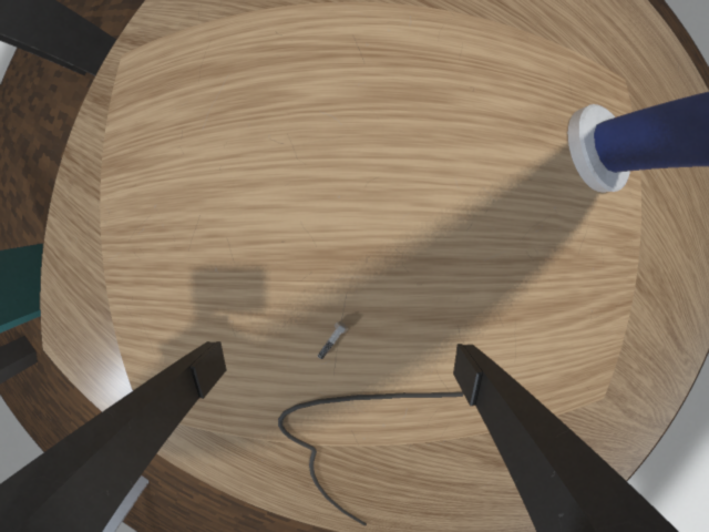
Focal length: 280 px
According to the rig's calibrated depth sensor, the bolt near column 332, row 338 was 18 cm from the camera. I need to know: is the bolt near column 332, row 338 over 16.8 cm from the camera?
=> Yes.
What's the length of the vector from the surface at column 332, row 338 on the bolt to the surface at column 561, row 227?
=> I get 19.1 cm.
